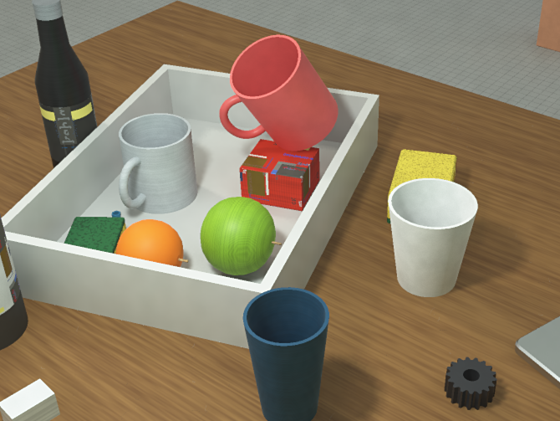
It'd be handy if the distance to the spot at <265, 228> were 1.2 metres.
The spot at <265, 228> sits 0.884 metres from the camera.
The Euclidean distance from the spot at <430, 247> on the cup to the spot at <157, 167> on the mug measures 0.33 metres.
